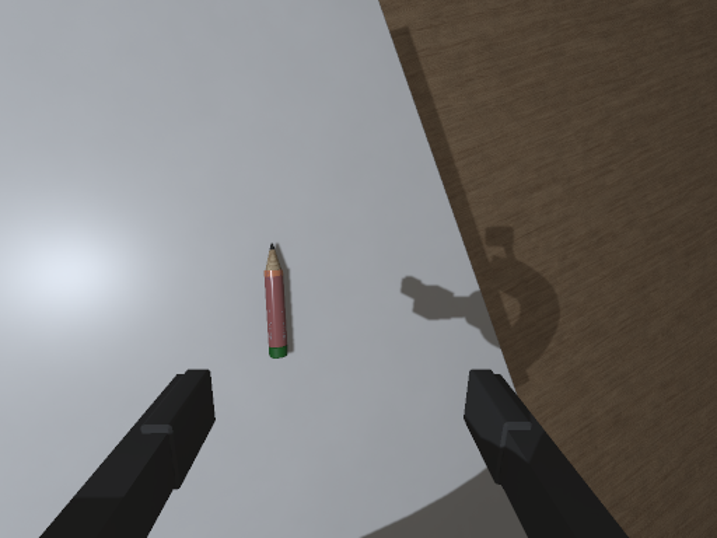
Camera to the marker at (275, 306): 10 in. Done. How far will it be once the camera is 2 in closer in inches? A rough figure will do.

8 in.

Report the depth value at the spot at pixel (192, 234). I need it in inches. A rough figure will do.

10 in.

